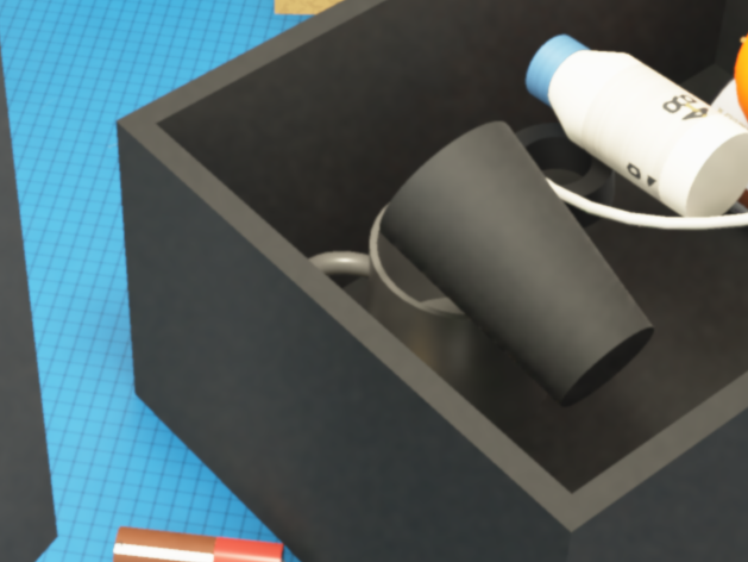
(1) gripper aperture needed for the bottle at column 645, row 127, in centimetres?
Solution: 4.3
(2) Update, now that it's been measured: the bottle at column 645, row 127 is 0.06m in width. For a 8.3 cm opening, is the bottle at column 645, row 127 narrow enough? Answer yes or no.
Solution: Yes.
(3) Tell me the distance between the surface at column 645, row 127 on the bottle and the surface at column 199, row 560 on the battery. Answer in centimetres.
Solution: 35.9
